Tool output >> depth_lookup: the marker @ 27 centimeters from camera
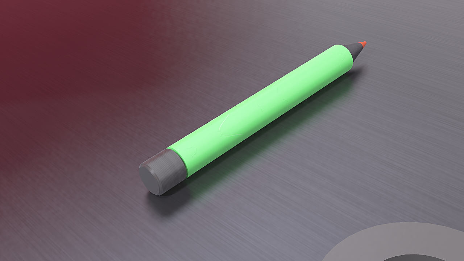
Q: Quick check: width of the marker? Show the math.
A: Distance from the camera = 27.0 cm (given)
Edge pixels: (246, 99), (263, 126)
Apparent span = sqrt((263 - 246)**2 + (126 - 99)**2) = 32 px
Focal length ~ 590 px
True span = distance from the camera * apparent span / focal length = 27.0 * 32 / 590 = 1.5 cm
